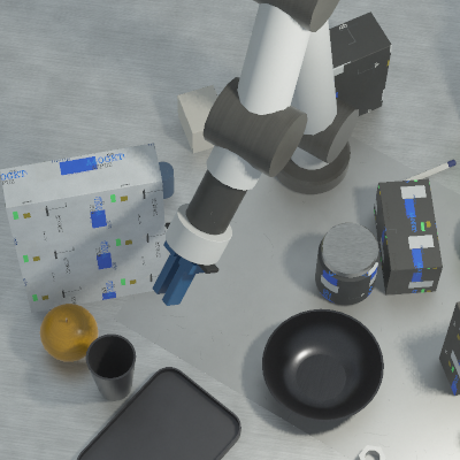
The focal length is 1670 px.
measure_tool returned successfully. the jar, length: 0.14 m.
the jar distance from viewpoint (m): 2.66
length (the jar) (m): 0.14
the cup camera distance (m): 2.7
